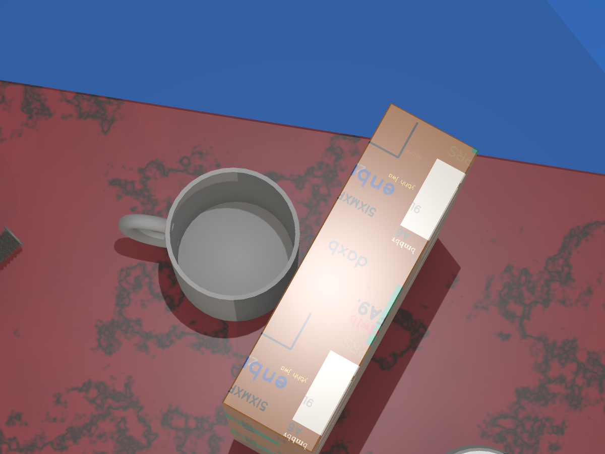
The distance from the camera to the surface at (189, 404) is 135cm.
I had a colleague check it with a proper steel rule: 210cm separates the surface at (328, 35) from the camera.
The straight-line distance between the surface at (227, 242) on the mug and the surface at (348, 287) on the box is 31cm.
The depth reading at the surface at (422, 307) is 138cm.
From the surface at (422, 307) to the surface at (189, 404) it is 18cm.
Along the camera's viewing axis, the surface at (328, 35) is 210cm out.
